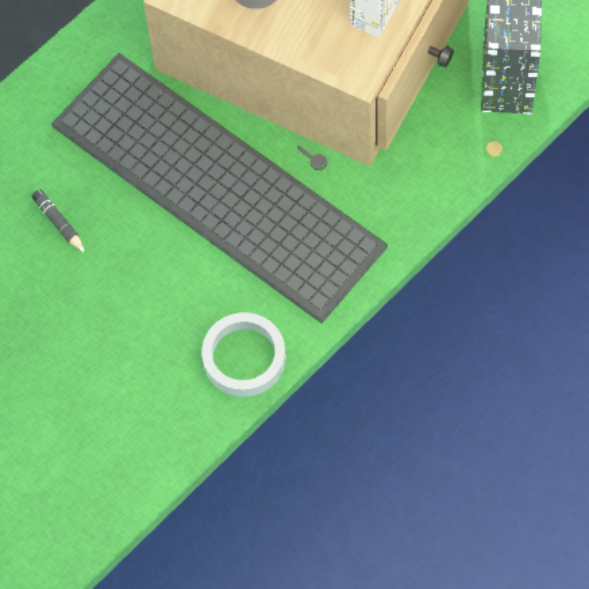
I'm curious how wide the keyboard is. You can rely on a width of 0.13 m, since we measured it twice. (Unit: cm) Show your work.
True size = 13.0 cm (your figure)
Answer: 13.0 cm
